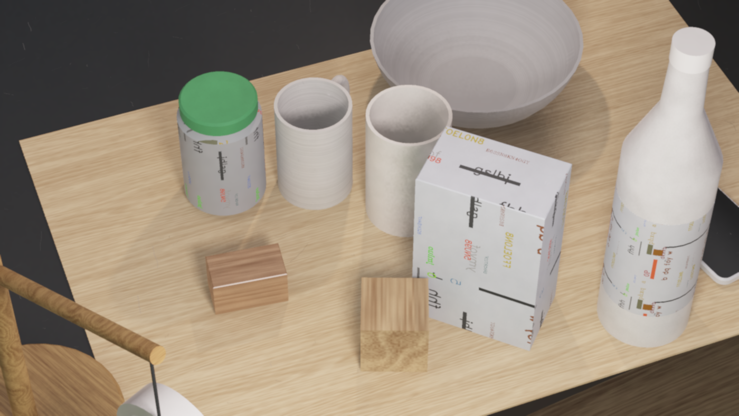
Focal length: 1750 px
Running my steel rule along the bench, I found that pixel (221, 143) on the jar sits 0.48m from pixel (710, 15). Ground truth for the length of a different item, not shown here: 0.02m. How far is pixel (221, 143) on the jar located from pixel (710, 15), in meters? 0.48m.
